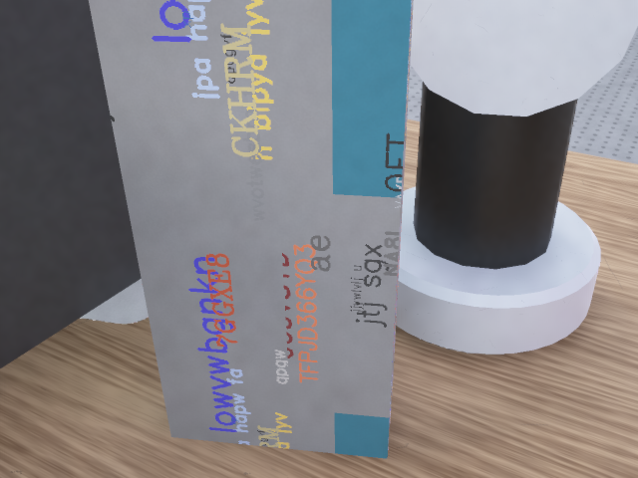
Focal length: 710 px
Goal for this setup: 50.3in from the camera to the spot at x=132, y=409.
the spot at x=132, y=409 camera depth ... 12.2in
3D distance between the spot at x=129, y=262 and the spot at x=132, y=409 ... 3.7in
